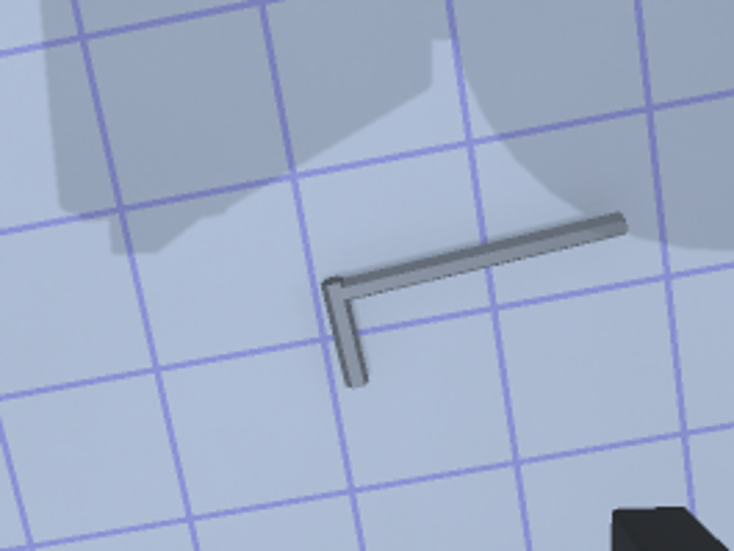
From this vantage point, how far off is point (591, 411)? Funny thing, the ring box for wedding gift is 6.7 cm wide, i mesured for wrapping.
approx. 19.8 cm

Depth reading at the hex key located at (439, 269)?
approx. 18.2 cm

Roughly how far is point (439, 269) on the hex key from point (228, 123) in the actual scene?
approx. 4.2 cm

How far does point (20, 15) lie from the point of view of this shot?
approx. 16.2 cm

